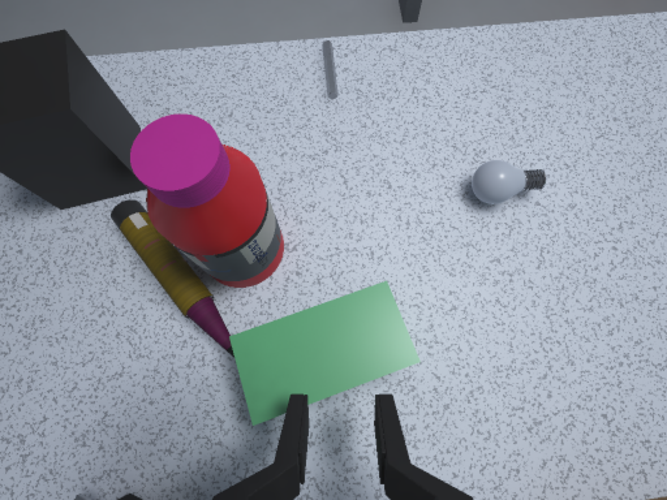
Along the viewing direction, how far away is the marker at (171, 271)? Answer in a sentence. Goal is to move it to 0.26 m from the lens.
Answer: The camera sees the marker at (171, 271) at a depth of 0.201 m.
